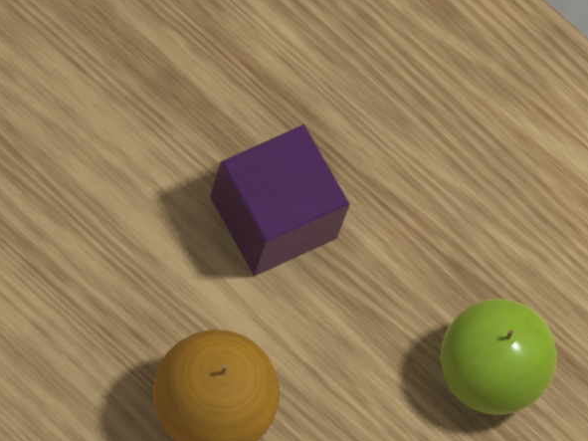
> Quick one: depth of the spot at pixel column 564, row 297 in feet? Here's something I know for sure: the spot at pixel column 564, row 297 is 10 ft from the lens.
10 ft
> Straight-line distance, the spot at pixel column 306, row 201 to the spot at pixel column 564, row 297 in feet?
0.7 ft
